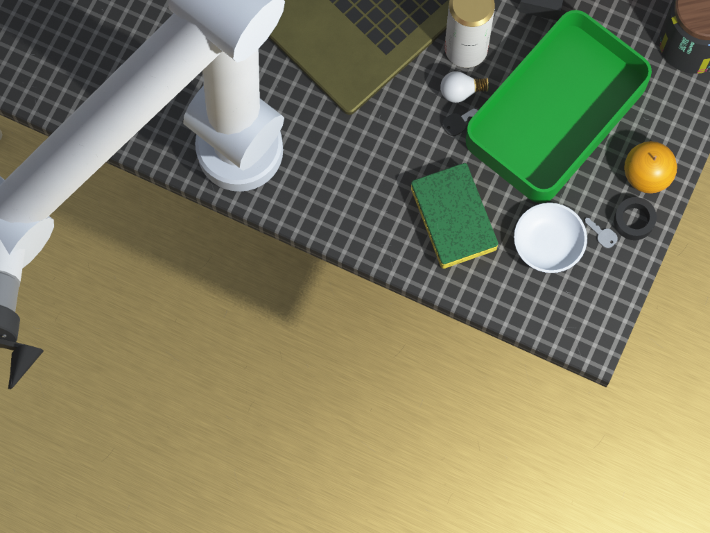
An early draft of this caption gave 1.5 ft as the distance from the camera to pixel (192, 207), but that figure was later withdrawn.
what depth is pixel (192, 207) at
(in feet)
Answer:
9.8
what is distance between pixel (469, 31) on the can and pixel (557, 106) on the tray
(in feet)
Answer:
0.5
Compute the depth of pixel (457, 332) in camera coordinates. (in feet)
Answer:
9.6
